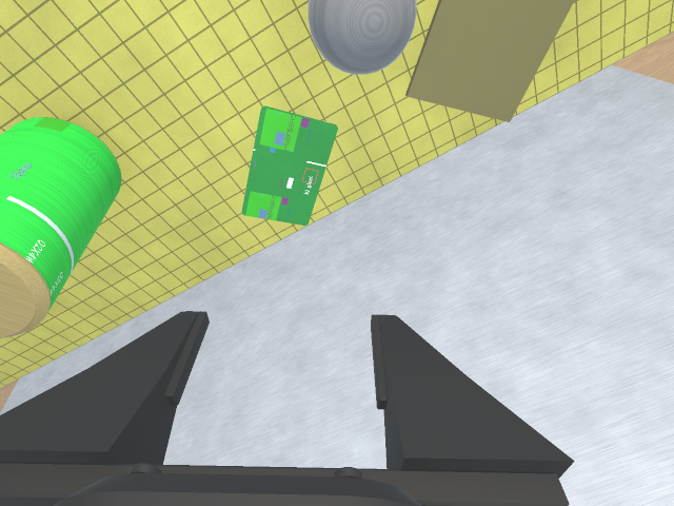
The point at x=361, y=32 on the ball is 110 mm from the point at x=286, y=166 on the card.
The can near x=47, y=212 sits 167 mm from the camera.
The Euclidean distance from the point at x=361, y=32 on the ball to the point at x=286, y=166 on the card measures 110 mm.
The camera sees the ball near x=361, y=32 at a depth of 170 mm.
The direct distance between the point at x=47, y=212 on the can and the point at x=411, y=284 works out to 554 mm.
